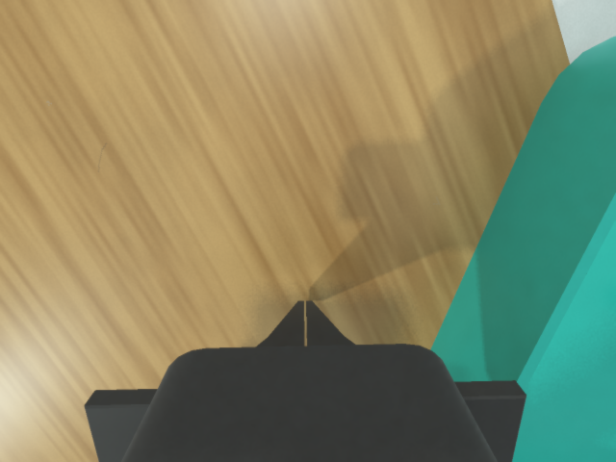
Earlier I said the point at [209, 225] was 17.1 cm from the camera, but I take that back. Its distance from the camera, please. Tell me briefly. The depth of the point at [209, 225] is 14.7 cm.
